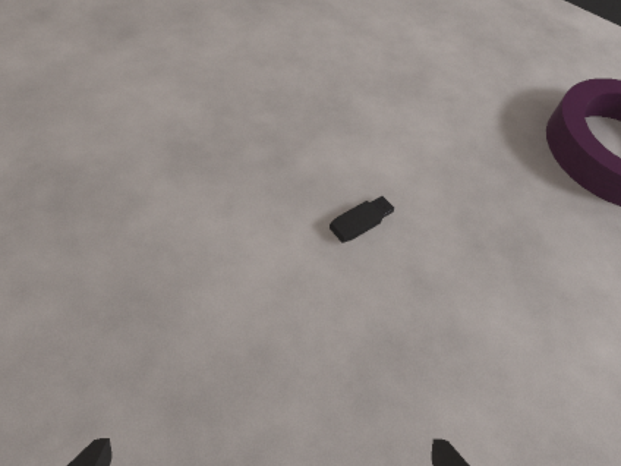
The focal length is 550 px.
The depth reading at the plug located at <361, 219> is 334 mm.
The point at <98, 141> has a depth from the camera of 349 mm.
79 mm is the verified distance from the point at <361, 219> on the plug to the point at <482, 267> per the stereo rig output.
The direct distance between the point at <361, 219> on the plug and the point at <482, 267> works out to 79 mm.
